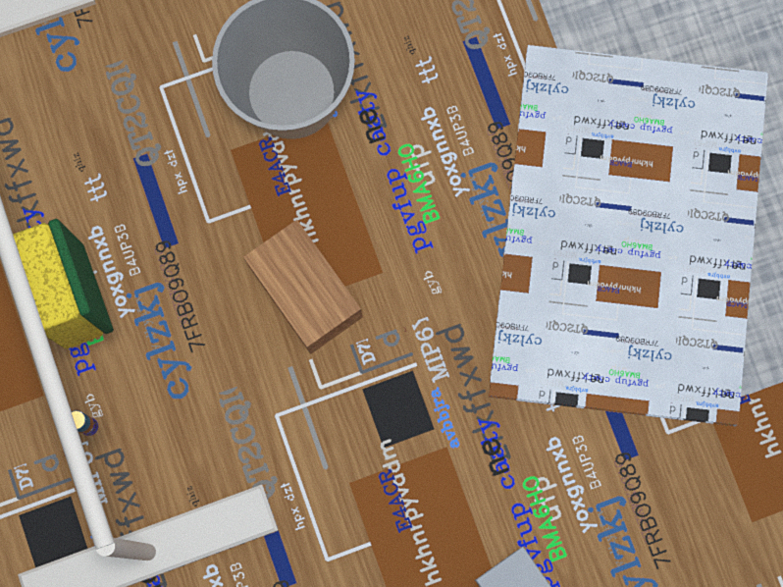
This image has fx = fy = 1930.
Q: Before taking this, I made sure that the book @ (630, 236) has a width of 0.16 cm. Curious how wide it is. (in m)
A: It looks closer to 0.157 meters, so I'd double-check that 0.16 cm.
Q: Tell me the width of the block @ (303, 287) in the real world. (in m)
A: 0.041 meters.
